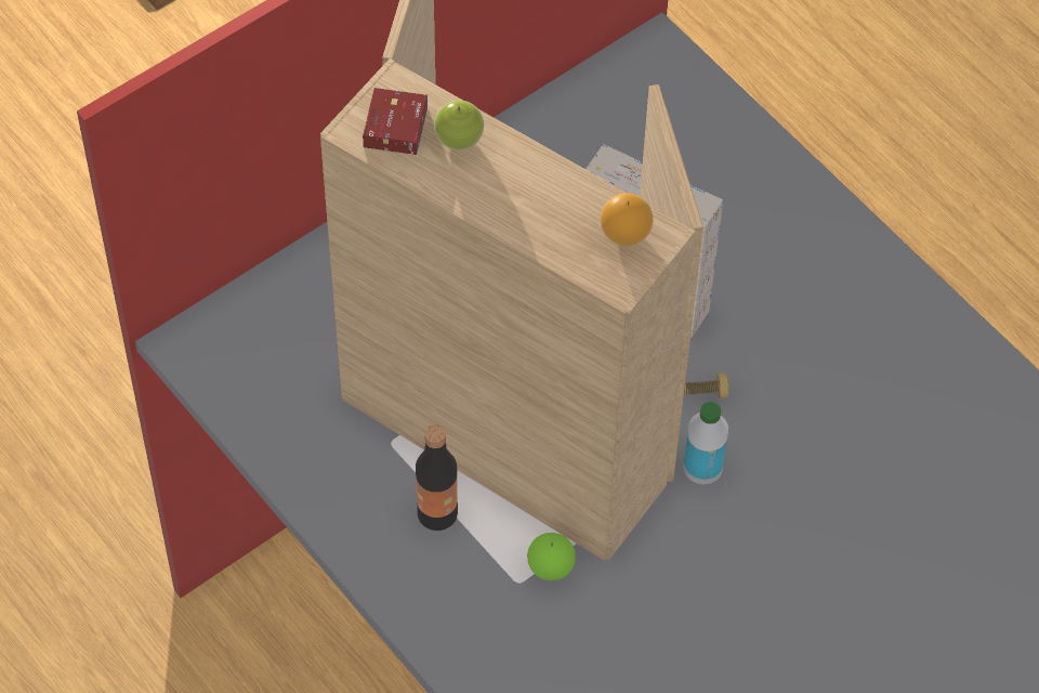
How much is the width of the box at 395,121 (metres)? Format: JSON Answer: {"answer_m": 0.07}
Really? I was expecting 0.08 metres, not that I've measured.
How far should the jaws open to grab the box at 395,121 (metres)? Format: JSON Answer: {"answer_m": 0.07}
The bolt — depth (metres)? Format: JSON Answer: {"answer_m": 4.16}
